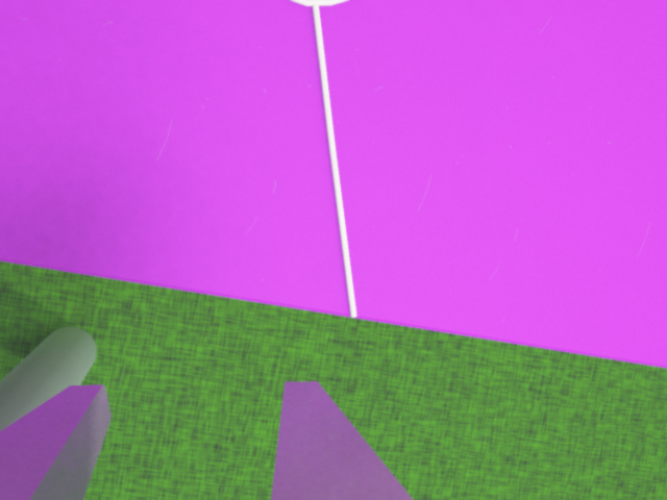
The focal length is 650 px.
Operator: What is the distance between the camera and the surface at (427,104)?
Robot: Measured from the camera, the surface at (427,104) is 16 in away.
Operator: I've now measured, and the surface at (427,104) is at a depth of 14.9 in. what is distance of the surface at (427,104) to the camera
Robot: The camera is separated from the surface at (427,104) by 14.9 in.
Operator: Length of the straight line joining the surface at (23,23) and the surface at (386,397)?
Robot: The 3D distance between the surface at (23,23) and the surface at (386,397) comes to 38.1 in.
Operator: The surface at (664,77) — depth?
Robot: The surface at (664,77) has a depth from the camera of 16.1 in.
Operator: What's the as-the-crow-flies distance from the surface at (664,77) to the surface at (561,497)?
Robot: The segment joining the surface at (664,77) and the surface at (561,497) has a length of 42.3 in.
